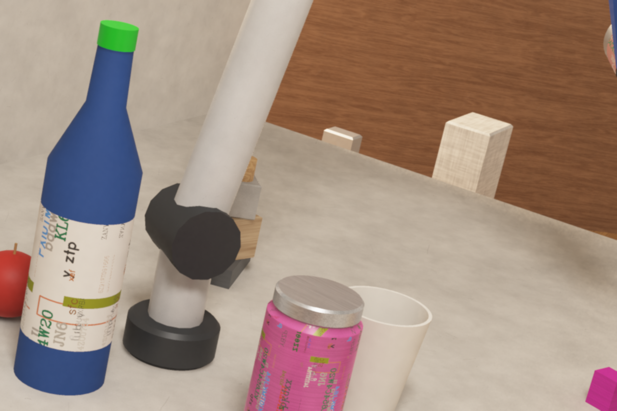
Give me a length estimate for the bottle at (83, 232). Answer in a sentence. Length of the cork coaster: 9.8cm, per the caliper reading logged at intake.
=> My estimate is 30.5cm.
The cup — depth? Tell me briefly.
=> About 111.5cm from the camera.
